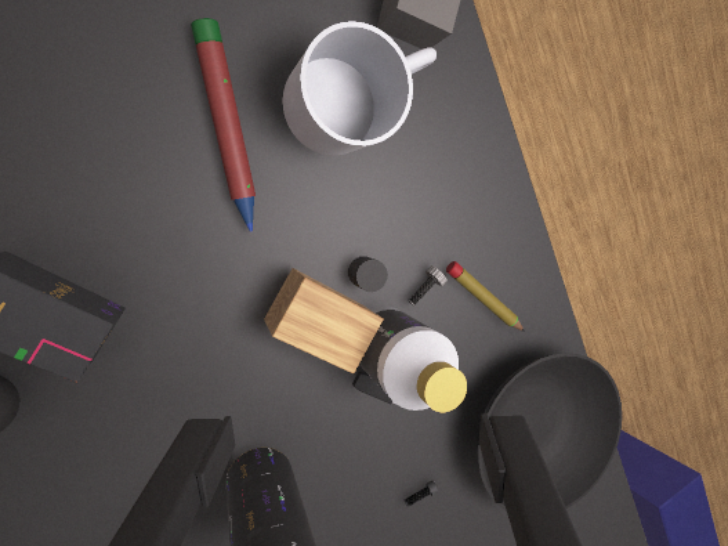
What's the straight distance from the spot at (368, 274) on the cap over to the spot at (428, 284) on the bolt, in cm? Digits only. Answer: 6
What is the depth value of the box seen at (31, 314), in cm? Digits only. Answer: 30
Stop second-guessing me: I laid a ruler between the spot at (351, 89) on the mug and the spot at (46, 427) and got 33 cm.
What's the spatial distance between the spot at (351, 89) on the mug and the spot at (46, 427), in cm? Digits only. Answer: 33
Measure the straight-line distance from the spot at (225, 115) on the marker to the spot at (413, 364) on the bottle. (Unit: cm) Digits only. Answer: 21
